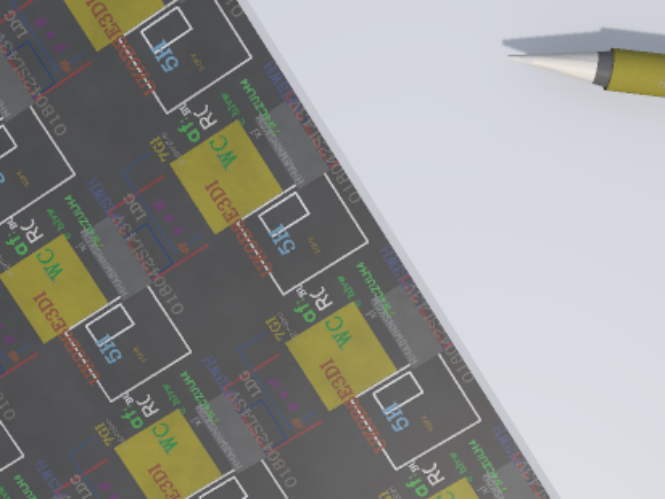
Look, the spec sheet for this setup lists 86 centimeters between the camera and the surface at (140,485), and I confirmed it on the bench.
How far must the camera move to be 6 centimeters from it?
80 centimeters

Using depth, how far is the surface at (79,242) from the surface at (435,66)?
71.4 centimeters

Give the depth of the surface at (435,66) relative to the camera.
16.9 centimeters

